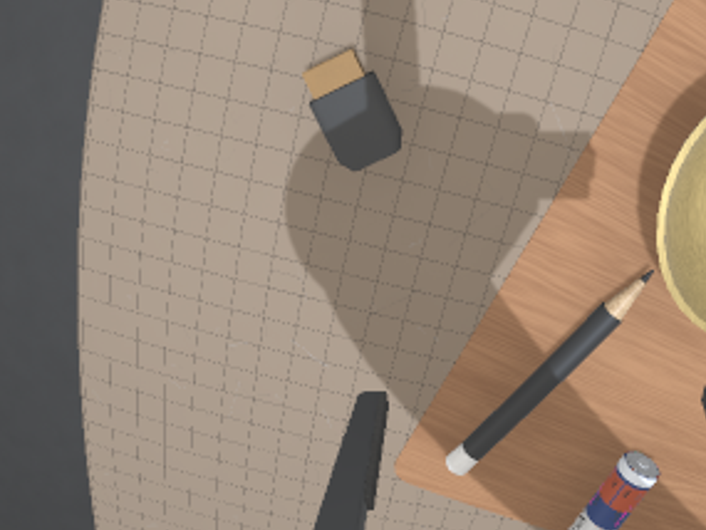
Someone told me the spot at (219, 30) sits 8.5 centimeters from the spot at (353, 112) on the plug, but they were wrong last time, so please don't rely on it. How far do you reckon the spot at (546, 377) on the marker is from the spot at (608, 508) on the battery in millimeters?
Close to 84 millimeters.
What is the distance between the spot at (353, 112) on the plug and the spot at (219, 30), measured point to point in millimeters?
That's roughly 64 millimeters.
